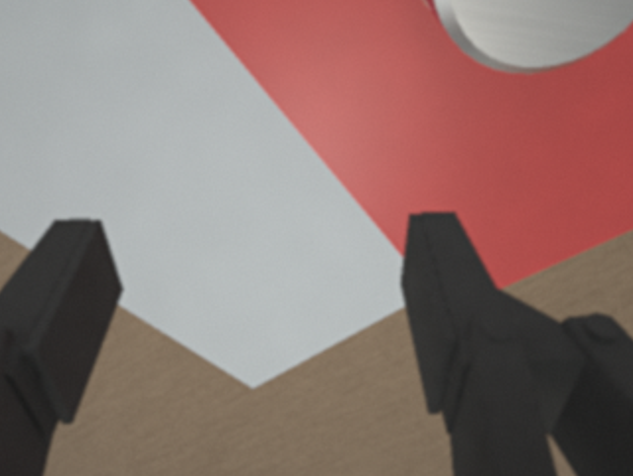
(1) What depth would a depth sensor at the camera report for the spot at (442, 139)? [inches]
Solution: 12.1 inches
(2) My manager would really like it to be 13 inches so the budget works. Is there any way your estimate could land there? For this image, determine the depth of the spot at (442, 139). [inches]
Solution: 12.1 inches
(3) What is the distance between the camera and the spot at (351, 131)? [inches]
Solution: 11.8 inches
